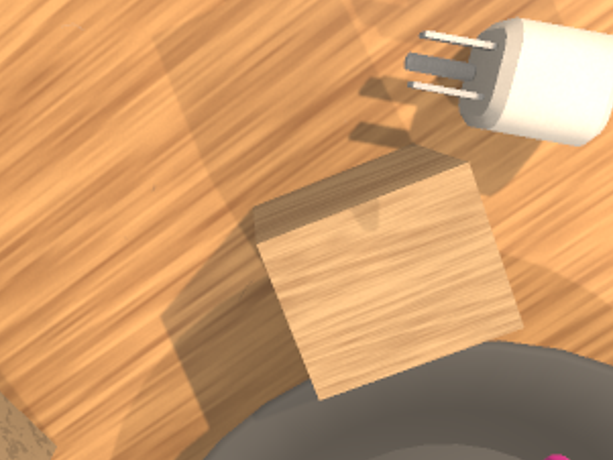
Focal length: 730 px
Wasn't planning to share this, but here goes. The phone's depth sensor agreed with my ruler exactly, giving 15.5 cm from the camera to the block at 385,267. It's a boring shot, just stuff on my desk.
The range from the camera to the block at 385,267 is 15.5 cm.
